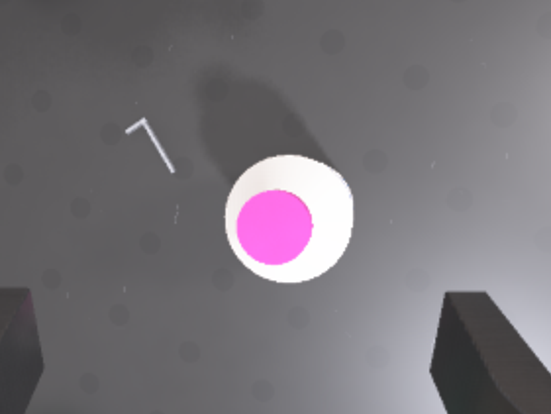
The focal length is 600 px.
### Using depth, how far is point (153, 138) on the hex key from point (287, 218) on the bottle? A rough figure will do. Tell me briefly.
Looks like 0.2 m.

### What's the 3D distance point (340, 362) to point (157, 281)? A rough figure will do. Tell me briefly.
Estimated: 0.14 m.

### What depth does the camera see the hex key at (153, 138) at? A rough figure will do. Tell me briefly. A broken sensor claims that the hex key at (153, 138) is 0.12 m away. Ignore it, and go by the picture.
Roughly 0.41 m.

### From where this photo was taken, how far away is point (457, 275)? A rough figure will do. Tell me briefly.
Maybe 0.39 m.

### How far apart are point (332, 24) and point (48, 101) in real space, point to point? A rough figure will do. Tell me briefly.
approx 0.21 m

